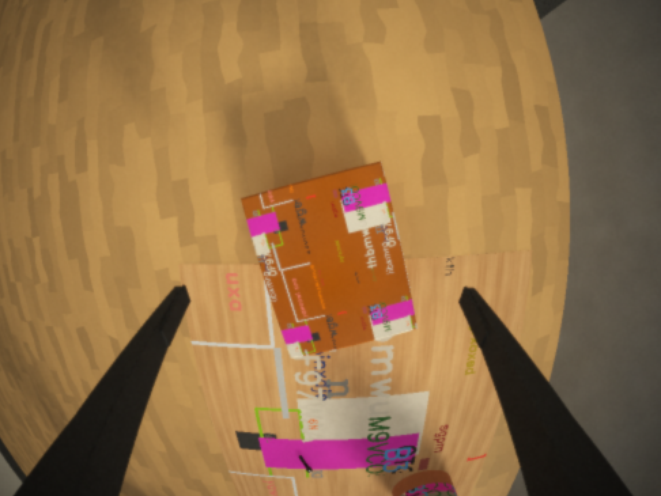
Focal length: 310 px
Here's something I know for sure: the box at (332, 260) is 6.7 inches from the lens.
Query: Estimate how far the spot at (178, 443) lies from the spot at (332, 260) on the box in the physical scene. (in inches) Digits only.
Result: 11.6
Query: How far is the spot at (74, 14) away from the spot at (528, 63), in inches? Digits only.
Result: 18.3
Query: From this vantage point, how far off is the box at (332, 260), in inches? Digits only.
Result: 6.7
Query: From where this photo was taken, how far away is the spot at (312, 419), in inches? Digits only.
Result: 10.1
